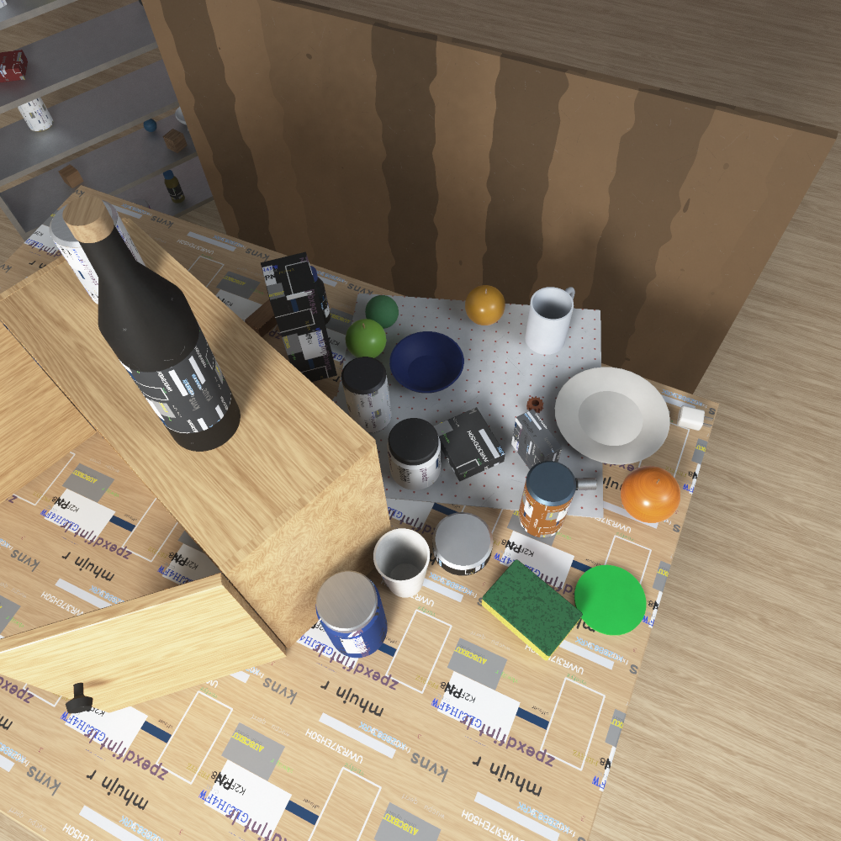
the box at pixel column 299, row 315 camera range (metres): 1.028
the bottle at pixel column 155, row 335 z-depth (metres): 0.591
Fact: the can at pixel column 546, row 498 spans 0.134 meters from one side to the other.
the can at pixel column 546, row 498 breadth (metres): 0.134
